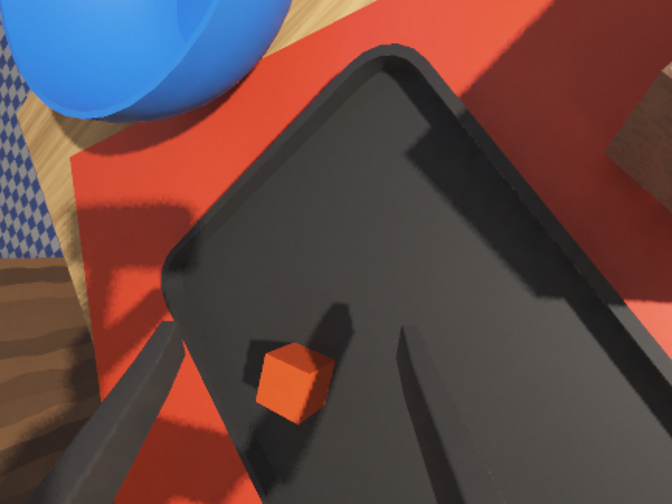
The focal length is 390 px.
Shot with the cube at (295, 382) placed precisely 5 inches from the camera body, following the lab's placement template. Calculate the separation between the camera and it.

5 inches.

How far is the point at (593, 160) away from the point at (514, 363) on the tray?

Approx. 2.4 inches.

